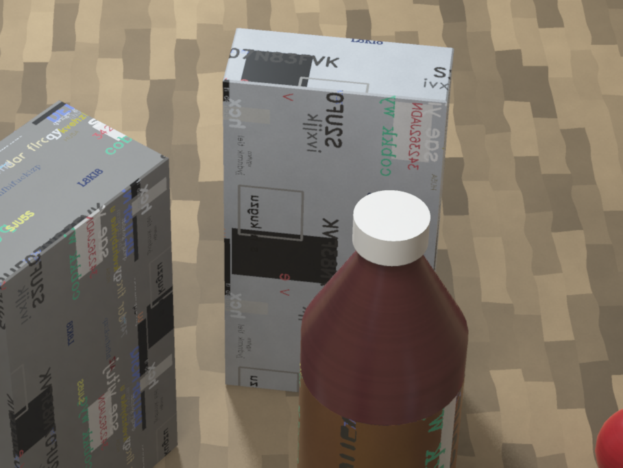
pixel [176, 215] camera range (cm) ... 113
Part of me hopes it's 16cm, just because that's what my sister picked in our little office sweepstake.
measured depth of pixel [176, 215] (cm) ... 113
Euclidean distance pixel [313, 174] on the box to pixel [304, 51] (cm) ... 6
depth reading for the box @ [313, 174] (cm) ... 94
